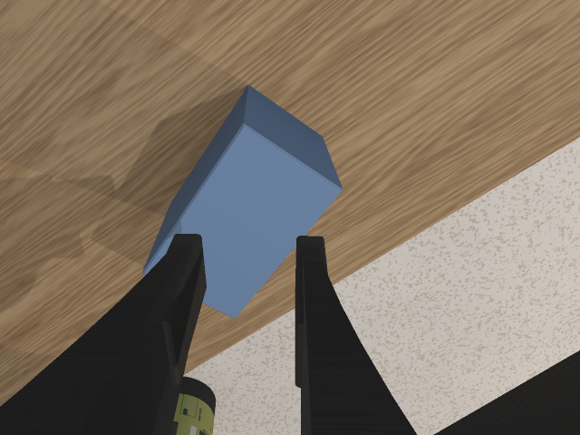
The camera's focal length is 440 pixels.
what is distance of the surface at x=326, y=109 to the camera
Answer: 23 cm
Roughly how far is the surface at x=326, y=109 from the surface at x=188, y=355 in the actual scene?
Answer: 19 cm
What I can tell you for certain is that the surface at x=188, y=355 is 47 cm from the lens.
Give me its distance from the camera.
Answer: 47 cm
